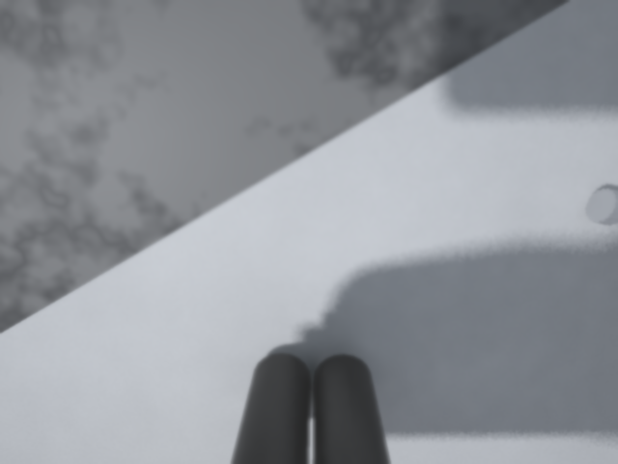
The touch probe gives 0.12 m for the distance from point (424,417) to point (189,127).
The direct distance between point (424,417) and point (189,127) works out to 0.12 m.
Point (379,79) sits 0.095 m from the camera.
